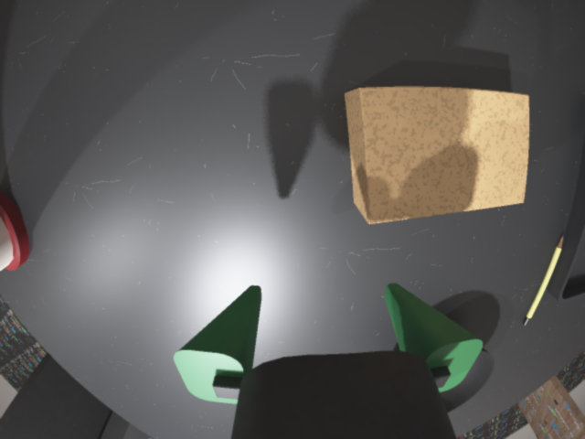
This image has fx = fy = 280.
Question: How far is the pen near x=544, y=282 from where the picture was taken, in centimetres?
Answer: Relative to the camera, the pen near x=544, y=282 sits at a depth of 23 cm.

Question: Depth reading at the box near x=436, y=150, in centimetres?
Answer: The depth at the box near x=436, y=150 is 14 cm.

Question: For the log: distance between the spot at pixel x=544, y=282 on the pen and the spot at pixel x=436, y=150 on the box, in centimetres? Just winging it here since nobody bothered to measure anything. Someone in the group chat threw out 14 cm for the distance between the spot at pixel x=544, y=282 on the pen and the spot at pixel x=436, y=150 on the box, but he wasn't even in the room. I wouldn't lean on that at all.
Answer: The 3D distance between the spot at pixel x=544, y=282 on the pen and the spot at pixel x=436, y=150 on the box comes to 26 cm.

